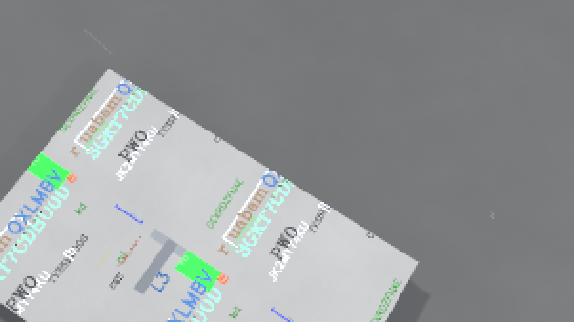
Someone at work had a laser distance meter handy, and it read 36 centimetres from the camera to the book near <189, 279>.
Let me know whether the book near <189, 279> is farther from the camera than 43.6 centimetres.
no
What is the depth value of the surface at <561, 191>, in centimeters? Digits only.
43
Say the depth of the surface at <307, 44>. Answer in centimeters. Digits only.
43.9
